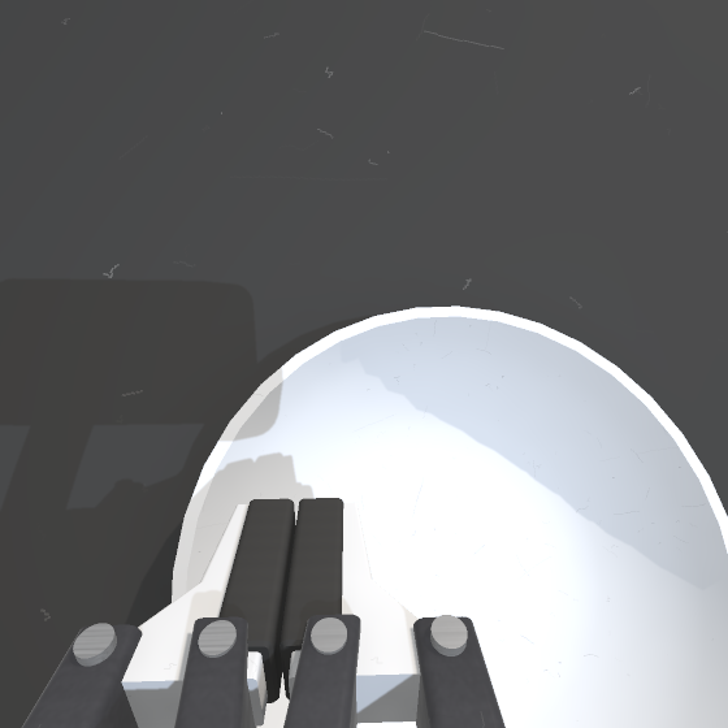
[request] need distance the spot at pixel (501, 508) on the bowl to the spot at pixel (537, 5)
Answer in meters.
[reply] 0.216 m
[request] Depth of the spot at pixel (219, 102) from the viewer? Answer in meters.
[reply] 0.177 m
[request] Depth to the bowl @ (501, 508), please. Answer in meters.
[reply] 0.136 m
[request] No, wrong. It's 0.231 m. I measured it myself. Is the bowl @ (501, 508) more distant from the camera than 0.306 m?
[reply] no
